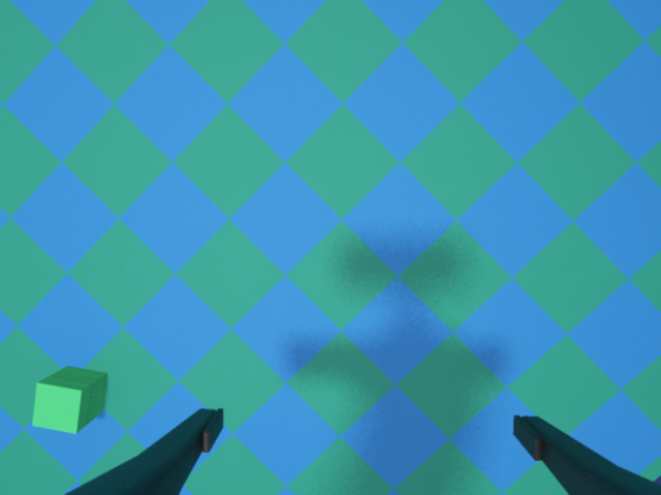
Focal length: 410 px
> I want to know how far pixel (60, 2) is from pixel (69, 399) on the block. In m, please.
0.246 m
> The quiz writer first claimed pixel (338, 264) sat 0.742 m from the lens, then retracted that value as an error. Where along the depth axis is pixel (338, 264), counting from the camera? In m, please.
0.267 m
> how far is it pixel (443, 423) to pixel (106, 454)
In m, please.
0.23 m
